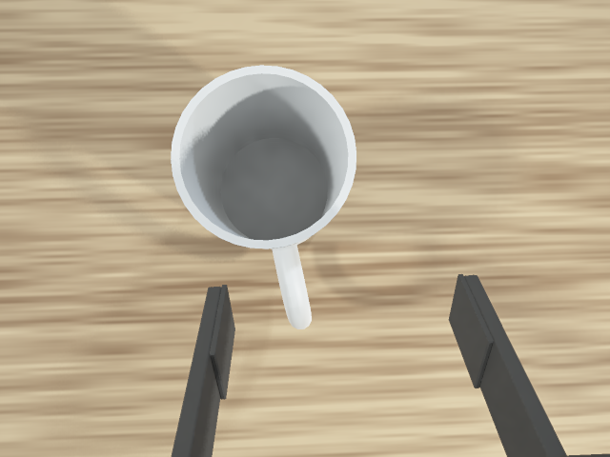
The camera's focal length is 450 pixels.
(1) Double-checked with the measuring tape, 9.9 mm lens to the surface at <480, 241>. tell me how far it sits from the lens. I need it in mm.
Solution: That 9.9 mm doesn't fit this picture. I'd estimate 260 mm.
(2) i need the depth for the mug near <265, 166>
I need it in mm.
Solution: Approximately 254 mm
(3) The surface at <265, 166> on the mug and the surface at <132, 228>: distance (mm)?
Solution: Approximately 83 mm
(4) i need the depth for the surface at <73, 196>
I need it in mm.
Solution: Approximately 254 mm
